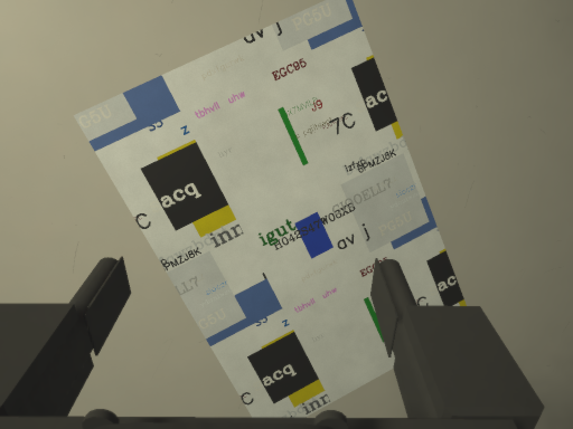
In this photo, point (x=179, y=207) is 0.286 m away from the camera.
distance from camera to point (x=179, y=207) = 0.286 m
